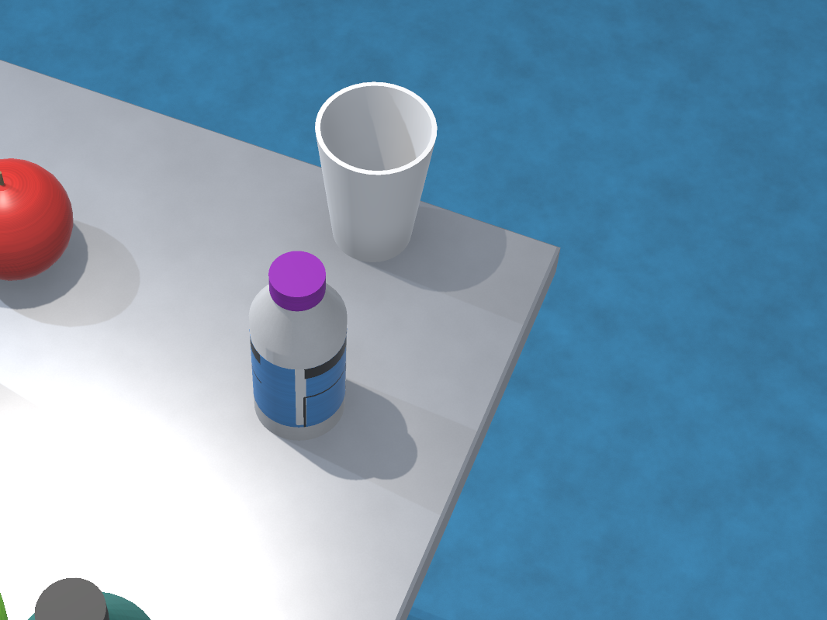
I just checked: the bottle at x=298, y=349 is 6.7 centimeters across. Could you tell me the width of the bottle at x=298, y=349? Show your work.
Physical span = 6.7 cm, as given
There's nothing to calculate: the width is 6.7 cm.
